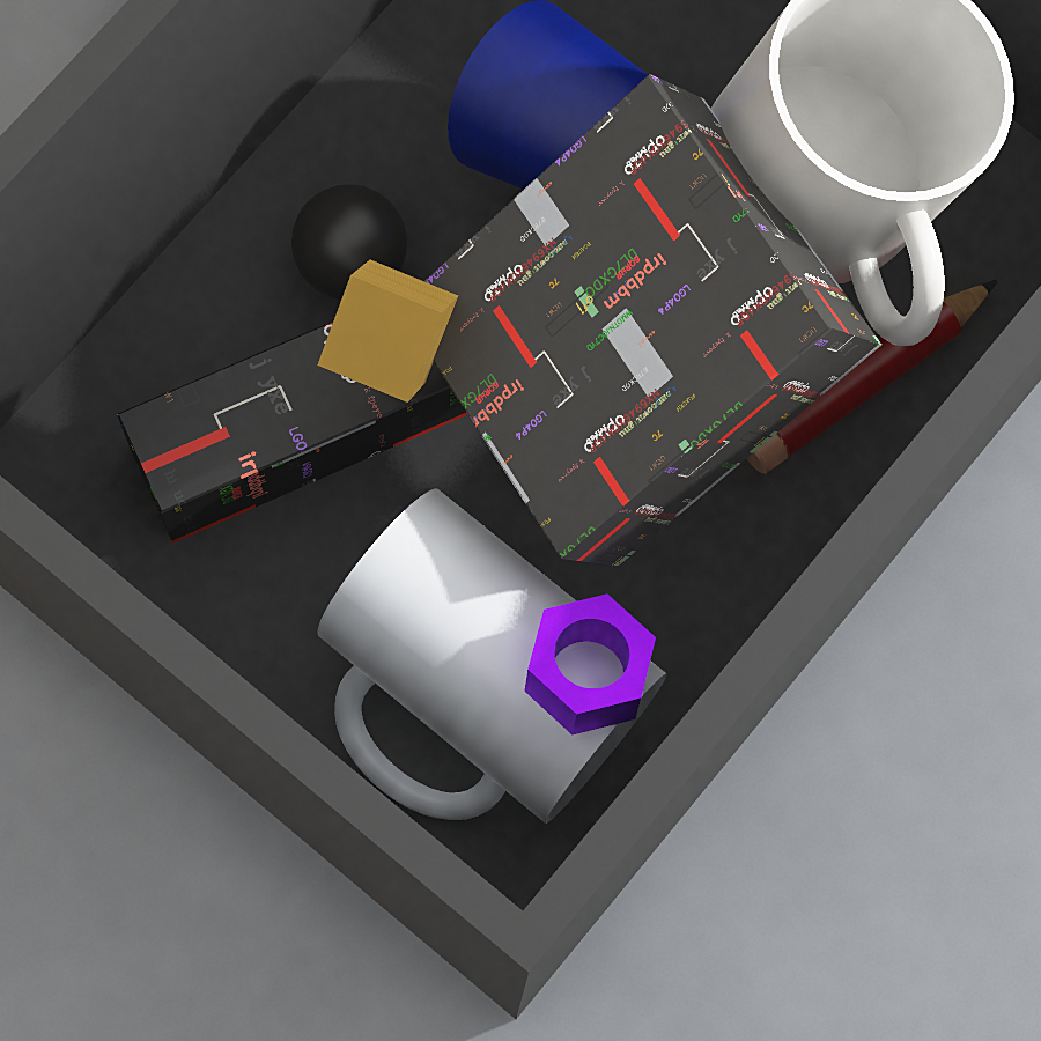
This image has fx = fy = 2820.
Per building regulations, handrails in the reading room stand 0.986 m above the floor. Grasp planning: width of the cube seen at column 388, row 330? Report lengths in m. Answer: about 0.035 m
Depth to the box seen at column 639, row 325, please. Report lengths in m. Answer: about 0.929 m
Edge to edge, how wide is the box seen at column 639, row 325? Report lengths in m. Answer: about 0.124 m
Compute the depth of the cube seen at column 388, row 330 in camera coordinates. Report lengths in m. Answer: about 0.938 m
